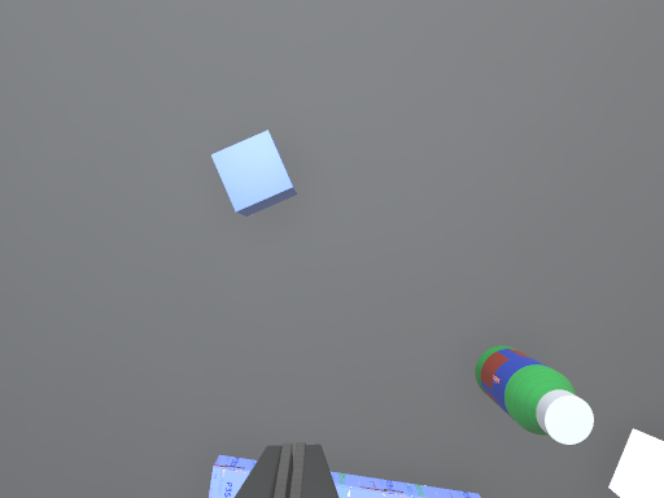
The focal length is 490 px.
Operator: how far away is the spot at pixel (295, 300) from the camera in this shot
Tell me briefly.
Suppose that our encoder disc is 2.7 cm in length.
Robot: The camera sees the spot at pixel (295, 300) at a depth of 42 cm.
